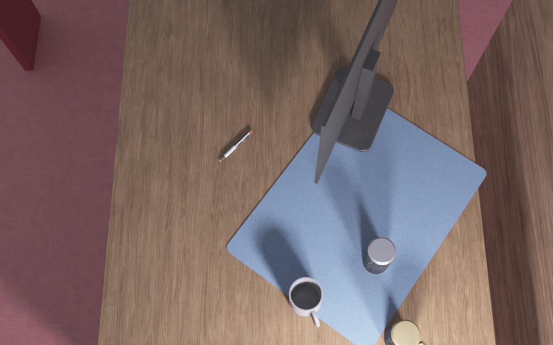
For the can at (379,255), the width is 0.06 m.
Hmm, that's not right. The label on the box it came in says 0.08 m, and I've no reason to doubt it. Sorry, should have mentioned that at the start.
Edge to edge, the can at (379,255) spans 0.08 m.
